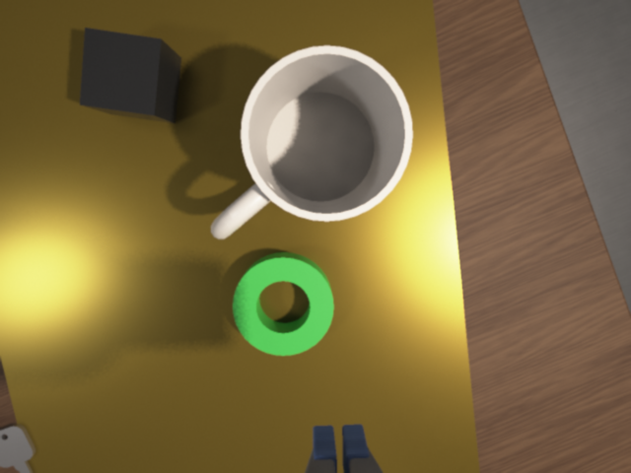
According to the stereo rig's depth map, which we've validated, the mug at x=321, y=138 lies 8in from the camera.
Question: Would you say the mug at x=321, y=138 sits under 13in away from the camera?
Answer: yes

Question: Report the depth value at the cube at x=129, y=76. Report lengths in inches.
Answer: 7

